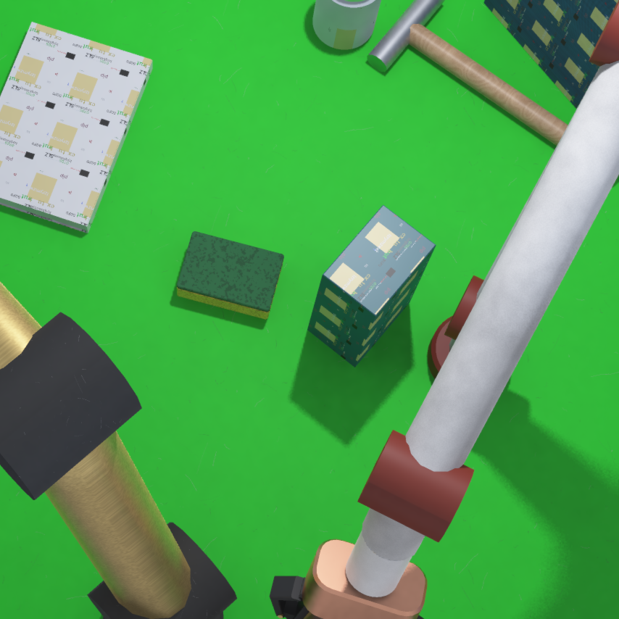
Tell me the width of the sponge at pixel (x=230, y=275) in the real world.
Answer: approximately 0.2 ft
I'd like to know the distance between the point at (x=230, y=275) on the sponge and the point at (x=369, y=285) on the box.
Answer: approximately 0.7 ft
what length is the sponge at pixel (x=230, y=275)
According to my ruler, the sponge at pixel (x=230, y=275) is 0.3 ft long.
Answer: 0.3 ft
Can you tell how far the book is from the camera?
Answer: approximately 5 ft
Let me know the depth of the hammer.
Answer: approximately 5.1 ft
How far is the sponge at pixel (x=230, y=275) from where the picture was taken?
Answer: approximately 4.9 ft
